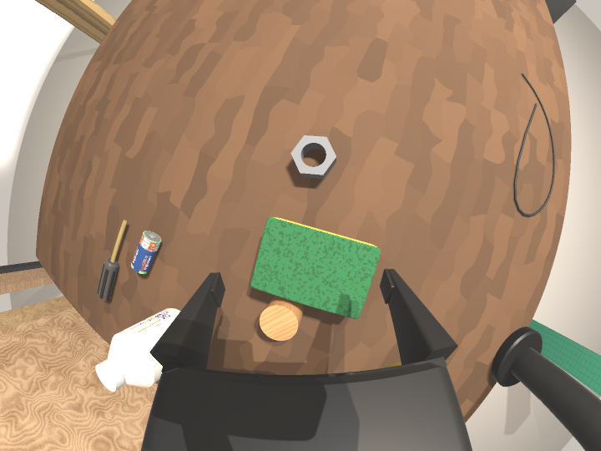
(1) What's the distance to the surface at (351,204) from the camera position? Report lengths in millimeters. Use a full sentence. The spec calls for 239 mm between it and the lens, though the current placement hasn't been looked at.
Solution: Measured from the camera, the surface at (351,204) is 240 millimeters away.
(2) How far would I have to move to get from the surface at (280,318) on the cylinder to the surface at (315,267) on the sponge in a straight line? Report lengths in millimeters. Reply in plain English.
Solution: Straight-line distance, the surface at (280,318) on the cylinder to the surface at (315,267) on the sponge: 58 millimeters.
